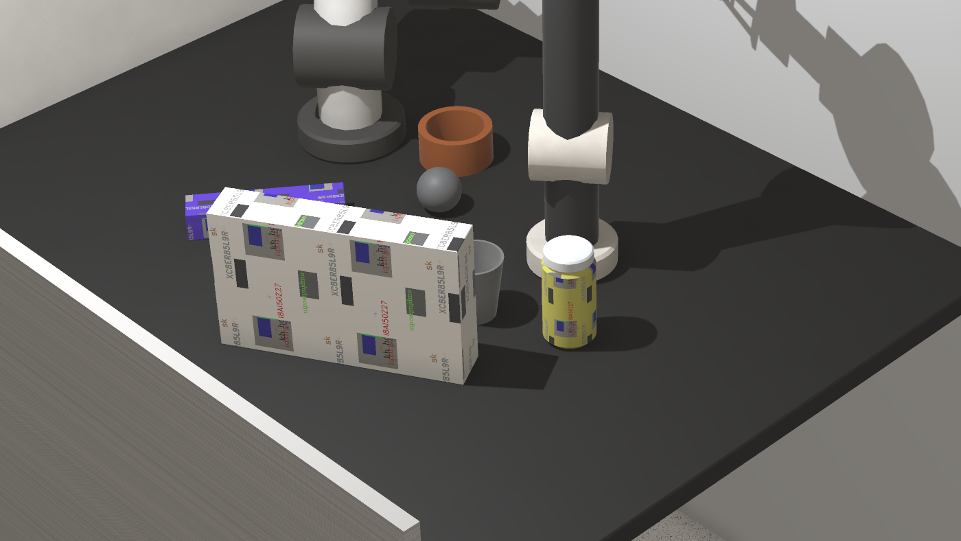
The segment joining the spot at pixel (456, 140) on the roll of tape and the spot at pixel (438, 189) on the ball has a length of 0.19m.
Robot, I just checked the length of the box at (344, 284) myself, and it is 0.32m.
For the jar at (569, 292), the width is 0.06m.
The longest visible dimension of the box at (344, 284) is 0.32m.
